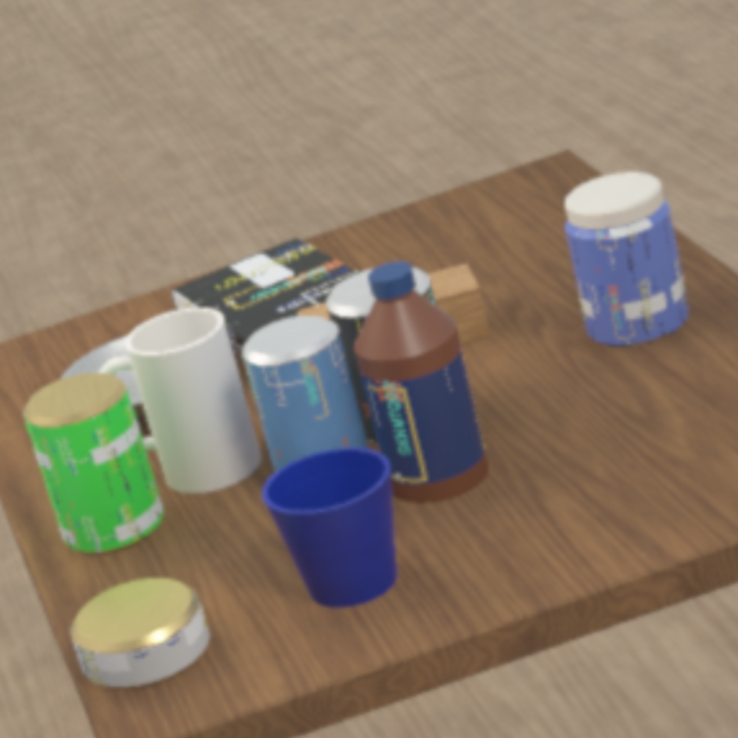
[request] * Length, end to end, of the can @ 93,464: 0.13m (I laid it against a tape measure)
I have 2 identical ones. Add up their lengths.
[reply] That would be 0.26m.
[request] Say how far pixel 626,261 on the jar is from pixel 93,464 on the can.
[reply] 0.43m
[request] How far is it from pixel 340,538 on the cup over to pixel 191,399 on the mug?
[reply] Straight line: 0.25m.
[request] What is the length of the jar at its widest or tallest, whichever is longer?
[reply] 0.13m end to end.
